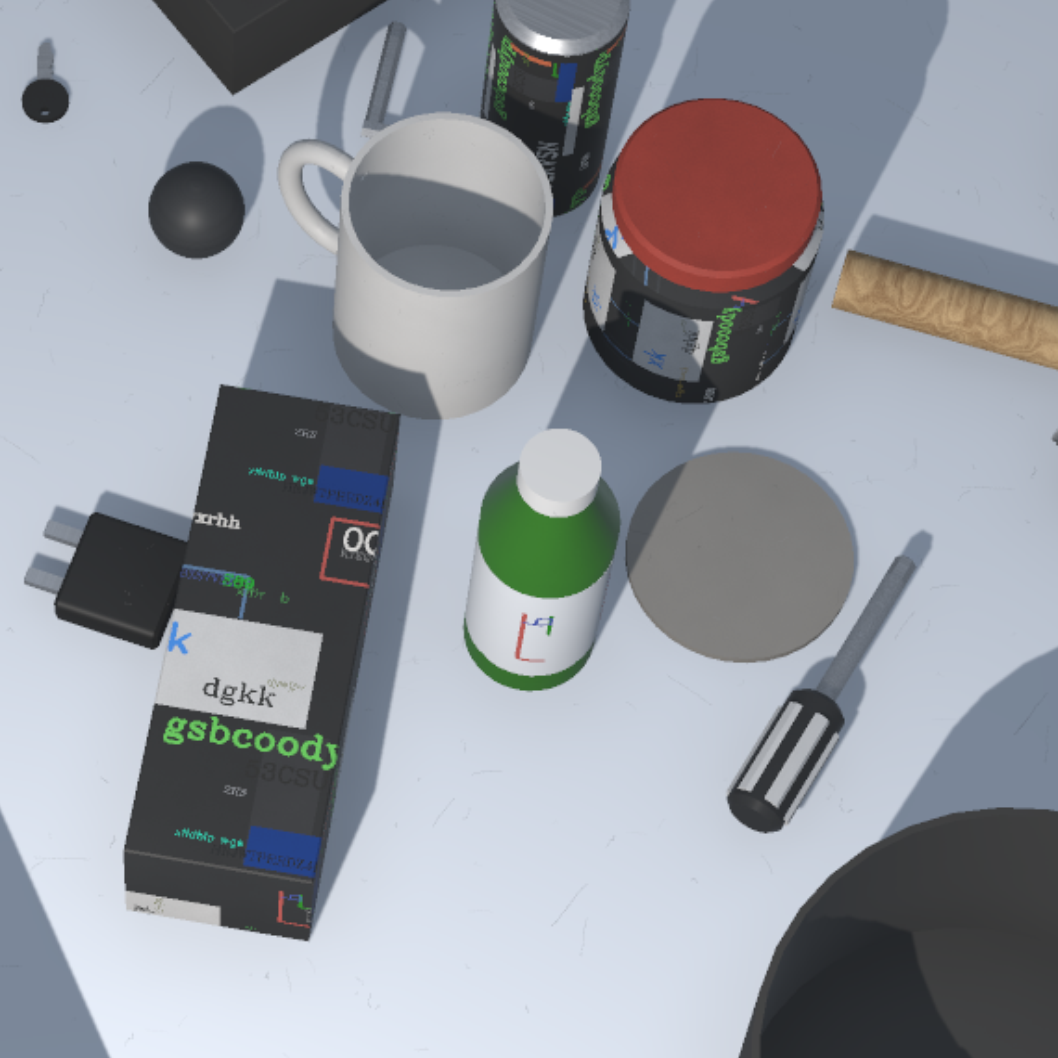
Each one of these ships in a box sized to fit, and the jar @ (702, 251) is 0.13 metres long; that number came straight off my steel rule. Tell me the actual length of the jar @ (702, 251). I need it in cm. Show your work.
Physical size ≈ 13.0 cm, as given
No estimate is needed, so the answer is 13.0 cm.
